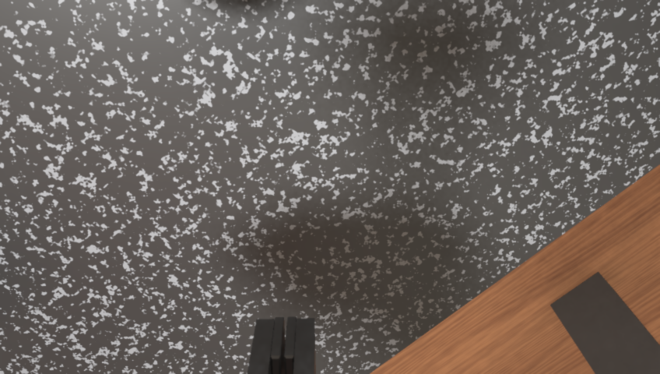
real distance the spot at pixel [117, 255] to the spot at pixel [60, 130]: 7.3cm.
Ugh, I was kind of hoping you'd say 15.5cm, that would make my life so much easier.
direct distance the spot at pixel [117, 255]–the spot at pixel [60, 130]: 7.3cm.
